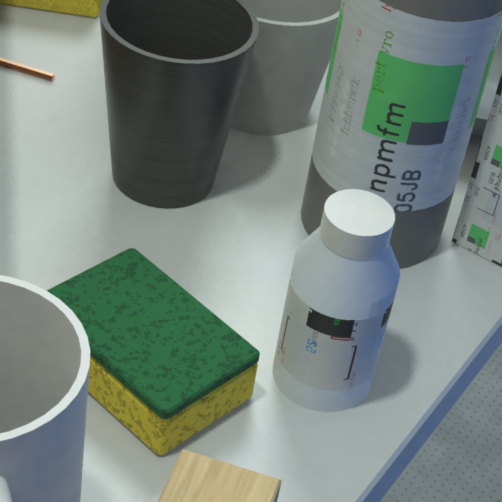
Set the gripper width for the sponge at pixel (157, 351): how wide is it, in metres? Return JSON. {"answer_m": 0.062}
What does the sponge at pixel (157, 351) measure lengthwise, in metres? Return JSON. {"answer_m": 0.091}
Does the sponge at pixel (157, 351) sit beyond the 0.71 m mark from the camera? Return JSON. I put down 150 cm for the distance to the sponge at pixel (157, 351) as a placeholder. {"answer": false}
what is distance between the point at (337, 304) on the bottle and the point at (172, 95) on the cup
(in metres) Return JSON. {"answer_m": 0.143}
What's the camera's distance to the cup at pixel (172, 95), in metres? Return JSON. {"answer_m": 0.63}
